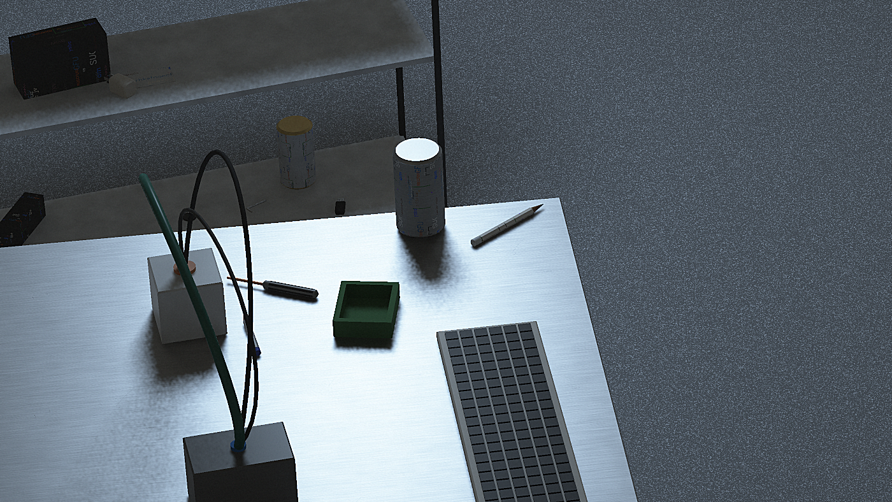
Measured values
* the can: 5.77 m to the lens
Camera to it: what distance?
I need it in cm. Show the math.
Depth ≈ 577.0 cm (your figure)
So the depth is 577.0 cm.
